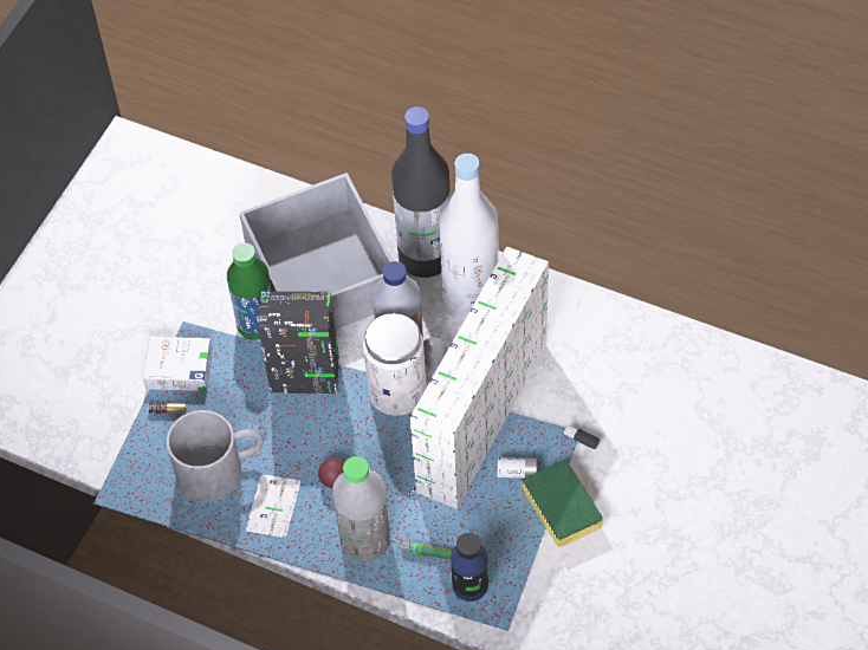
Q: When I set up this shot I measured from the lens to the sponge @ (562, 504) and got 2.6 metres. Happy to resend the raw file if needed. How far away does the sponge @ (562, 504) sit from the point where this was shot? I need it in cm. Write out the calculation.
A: Depth ≈ 260.0 cm (your figure)
No estimate is needed, so the answer is 260.0 cm.
